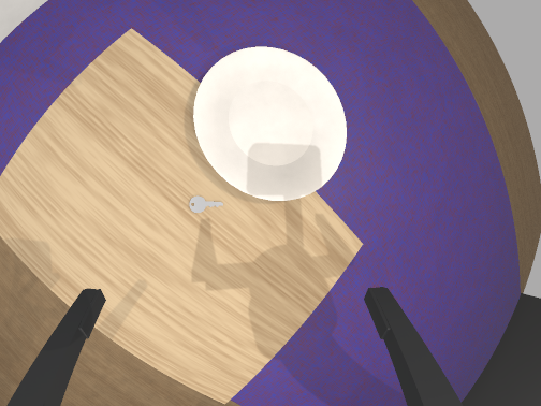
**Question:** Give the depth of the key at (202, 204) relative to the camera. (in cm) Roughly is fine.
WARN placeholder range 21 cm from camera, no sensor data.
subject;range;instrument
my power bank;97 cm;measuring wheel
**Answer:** 29 cm

